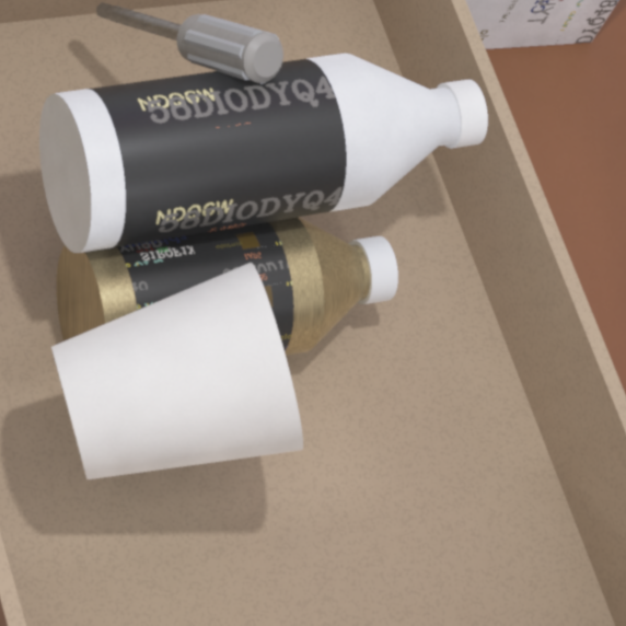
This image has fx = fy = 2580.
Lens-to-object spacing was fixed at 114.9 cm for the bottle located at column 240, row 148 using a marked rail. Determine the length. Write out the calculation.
Distance from the camera = 114.9 cm, as given
Endpoints: (43, 176), (486, 111)
Span in the image = √((486 − 43)² + (176 − 111)²) = 448 px
Real span = distance from the camera × span in the image / focal length = 114.9 × 448 / 2580 = 20.0 cm
